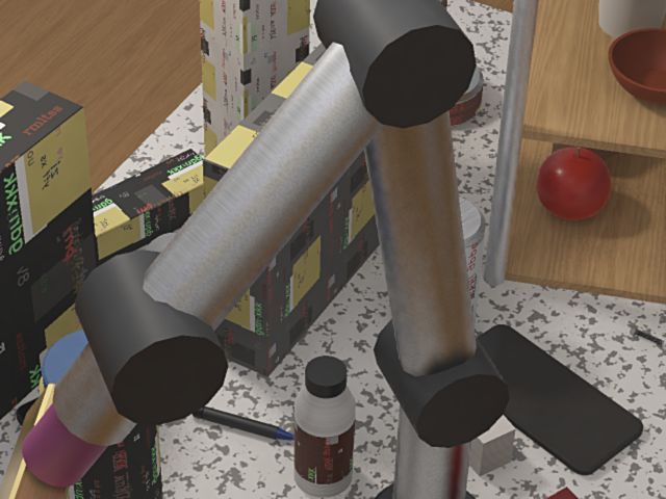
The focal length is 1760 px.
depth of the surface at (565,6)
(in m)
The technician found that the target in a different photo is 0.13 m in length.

1.512

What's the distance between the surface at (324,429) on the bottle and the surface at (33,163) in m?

0.282

